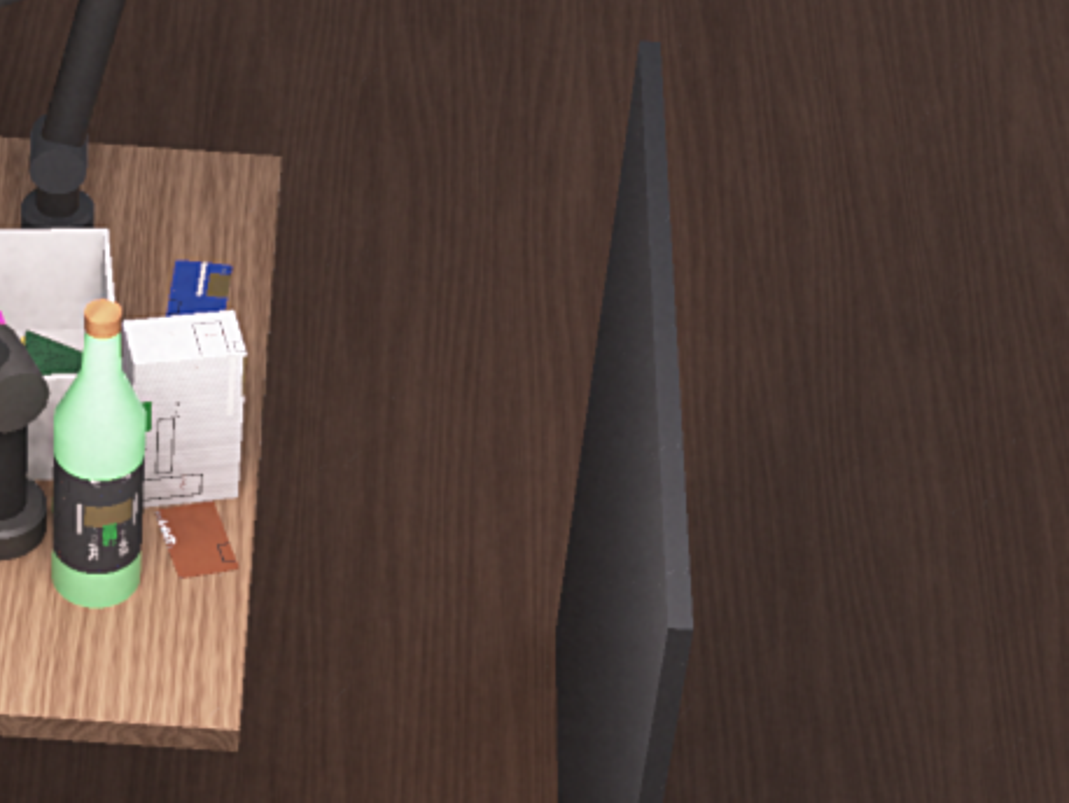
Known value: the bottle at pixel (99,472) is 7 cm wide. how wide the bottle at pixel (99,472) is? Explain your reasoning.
Physical size = 7.0 cm (from the question)
So the width is 7.0 cm.
